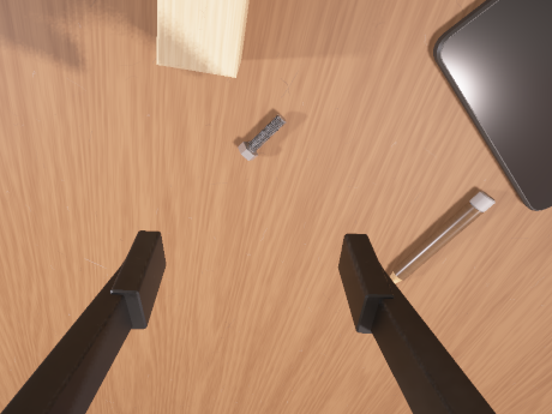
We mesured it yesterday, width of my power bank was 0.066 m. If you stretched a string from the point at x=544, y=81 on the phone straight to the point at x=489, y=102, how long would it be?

0.03 m.

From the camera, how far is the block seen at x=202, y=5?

0.151 m.

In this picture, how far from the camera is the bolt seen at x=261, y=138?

0.226 m.

